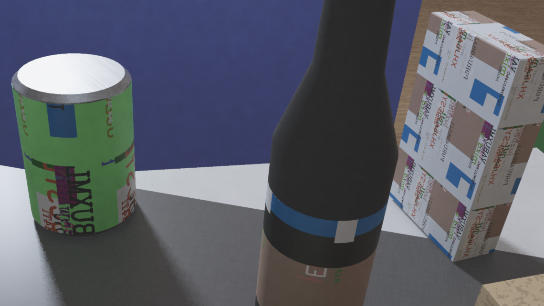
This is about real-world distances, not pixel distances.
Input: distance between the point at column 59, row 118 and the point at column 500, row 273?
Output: 32 cm
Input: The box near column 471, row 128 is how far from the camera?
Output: 38.4 cm
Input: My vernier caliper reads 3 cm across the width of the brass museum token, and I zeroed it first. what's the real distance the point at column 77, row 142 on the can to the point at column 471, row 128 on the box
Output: 25.7 cm
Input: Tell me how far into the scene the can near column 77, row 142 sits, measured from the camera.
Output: 36.6 cm
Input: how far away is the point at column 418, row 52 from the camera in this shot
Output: 312.7 cm
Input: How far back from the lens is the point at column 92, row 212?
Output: 39.7 cm
